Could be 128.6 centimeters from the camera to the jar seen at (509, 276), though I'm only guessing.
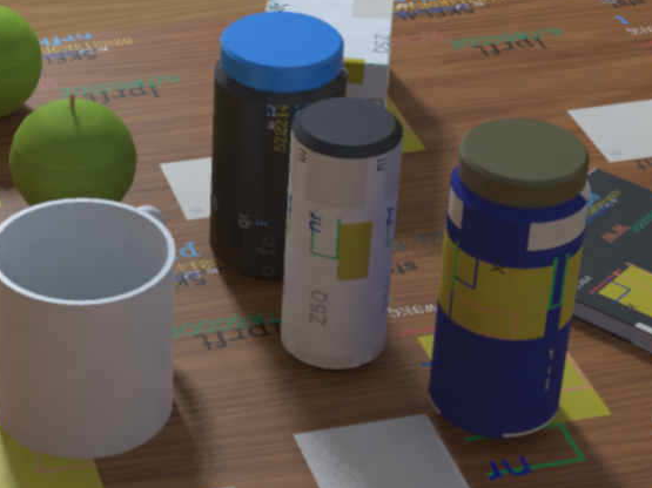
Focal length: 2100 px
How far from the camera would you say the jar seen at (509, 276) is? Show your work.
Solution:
True size ≈ 15.6 cm
Endpoints: (492, 438), (527, 118)
Apparent size = √((527 − 492)² + (438 − 118)²) = 322 px
Distance from the camera = focal length × true size / apparent size = 2100 × 15.6 / 322 = 101.7 cm
